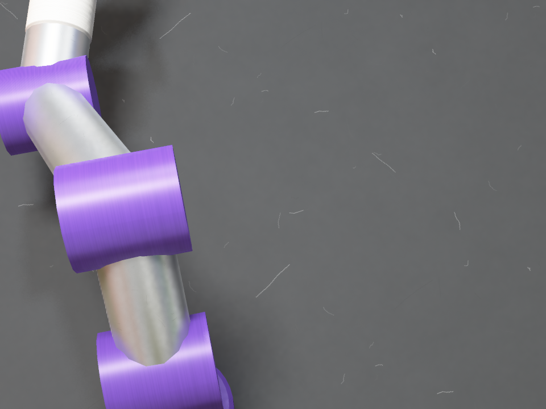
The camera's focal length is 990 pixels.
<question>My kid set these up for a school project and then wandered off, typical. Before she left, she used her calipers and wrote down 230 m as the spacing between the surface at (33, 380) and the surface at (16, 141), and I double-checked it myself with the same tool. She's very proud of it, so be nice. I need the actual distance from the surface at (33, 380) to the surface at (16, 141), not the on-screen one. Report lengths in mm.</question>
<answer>I think there's been a mix-up: it looks like 230 millimetres, not 230 m.</answer>
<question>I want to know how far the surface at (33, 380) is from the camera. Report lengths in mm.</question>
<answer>942 millimetres</answer>
